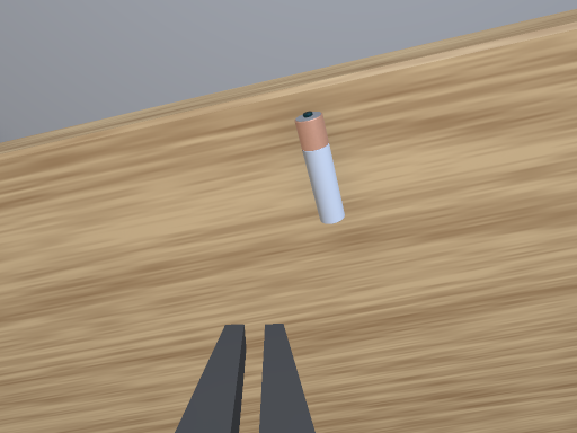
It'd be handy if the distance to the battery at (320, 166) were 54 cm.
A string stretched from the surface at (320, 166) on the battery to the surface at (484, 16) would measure 89 cm.
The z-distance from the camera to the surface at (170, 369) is 21 cm.
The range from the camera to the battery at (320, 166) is 14 cm.
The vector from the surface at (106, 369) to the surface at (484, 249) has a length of 20 cm.
